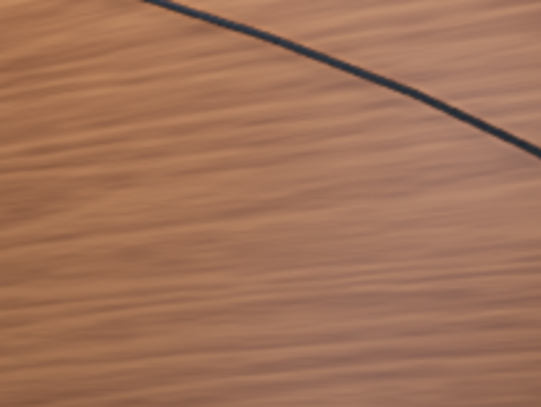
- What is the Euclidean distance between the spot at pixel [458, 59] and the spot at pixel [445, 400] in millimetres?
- Somewhere around 212 millimeters.
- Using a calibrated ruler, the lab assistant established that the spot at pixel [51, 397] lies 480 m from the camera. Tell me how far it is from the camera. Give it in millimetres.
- It looks closer to 484 millimeters, so I'd double-check that 480 m.
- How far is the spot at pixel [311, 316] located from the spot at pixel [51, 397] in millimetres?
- Around 209 millimeters, point to point.
